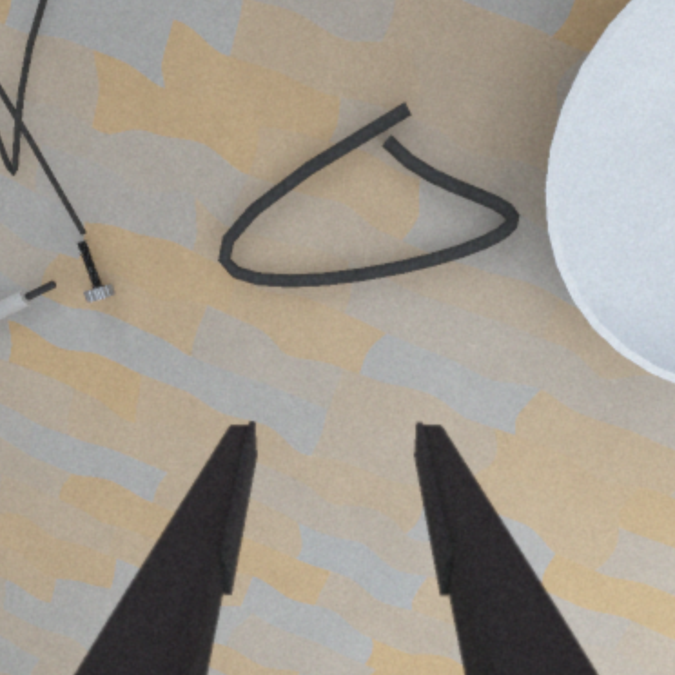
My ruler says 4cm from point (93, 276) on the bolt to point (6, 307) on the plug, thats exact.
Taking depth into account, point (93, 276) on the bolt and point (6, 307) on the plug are 4cm apart.
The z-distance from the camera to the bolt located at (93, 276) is 24cm.
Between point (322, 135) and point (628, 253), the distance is 11cm.
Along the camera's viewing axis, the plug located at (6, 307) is 25cm out.
